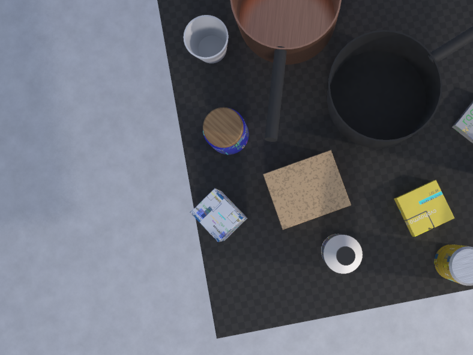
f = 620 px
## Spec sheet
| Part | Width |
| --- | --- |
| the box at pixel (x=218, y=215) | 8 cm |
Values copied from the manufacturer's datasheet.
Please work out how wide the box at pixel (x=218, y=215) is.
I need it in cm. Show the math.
Physical size = 8.0 cm (from the question)
So the width is 8.0 cm.
